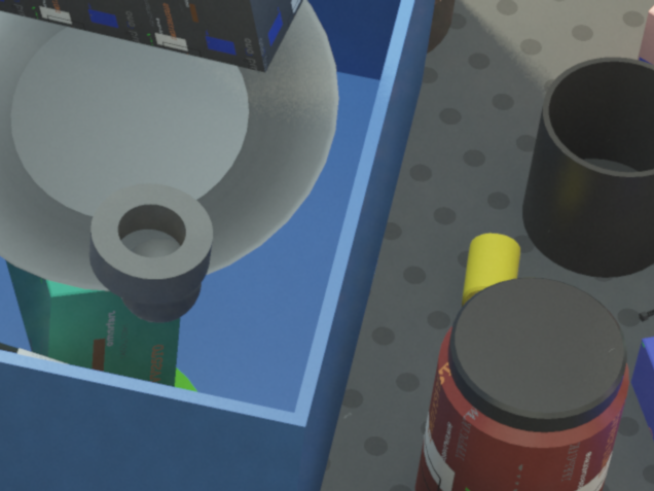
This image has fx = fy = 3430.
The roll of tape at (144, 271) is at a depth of 1.6 m.
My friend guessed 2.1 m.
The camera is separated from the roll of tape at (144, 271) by 1.6 m.
